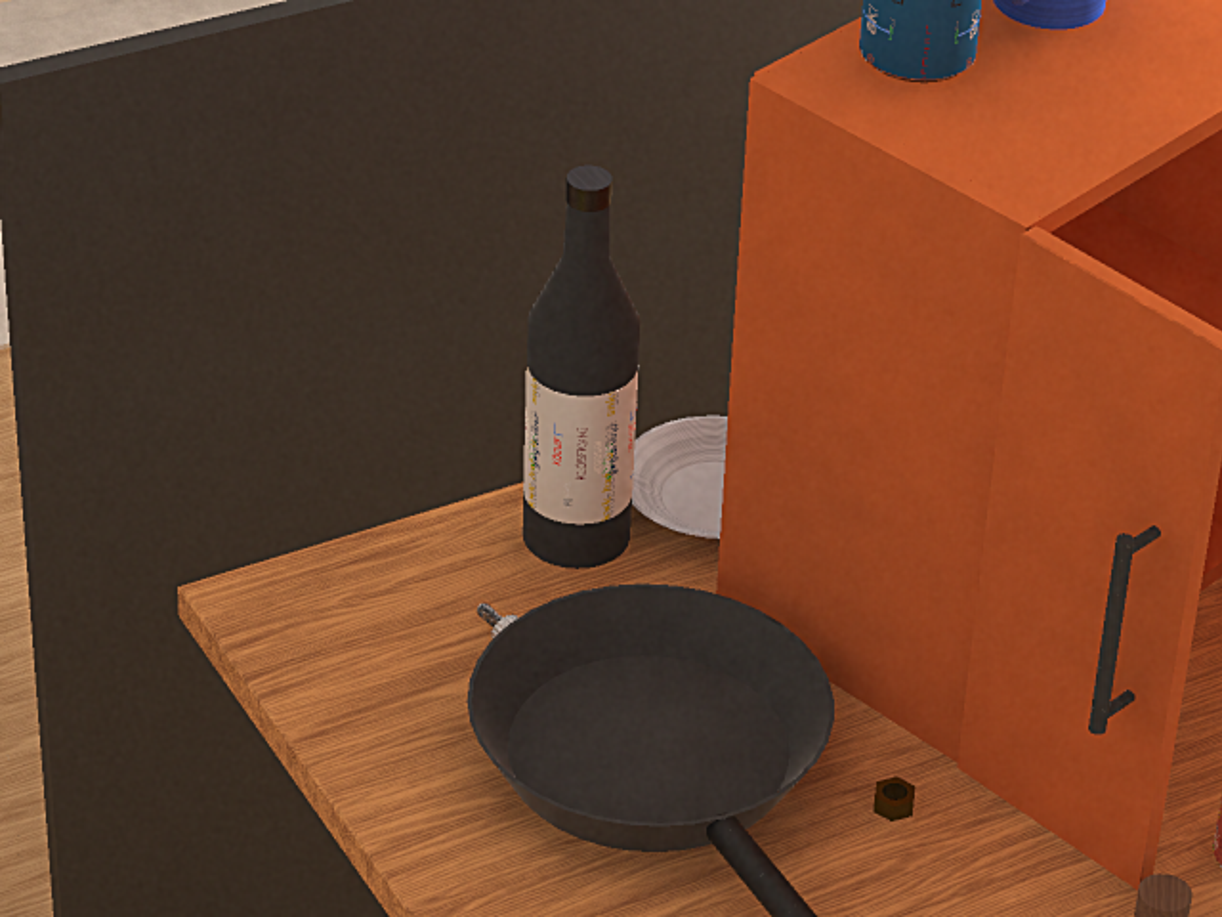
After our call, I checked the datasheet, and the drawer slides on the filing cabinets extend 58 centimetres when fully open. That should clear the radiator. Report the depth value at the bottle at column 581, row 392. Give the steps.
Real size ~ 7.4 cm
Edge pixels: (528, 366), (637, 369)
Apparent size = sqrt((637 - 528)**2 + (369 - 366)**2) = 109 px
Focal length ~ 3810 px
Distance = focal length * real size / apparent size = 3810 * 7.4 / 109 = 258.7 cm
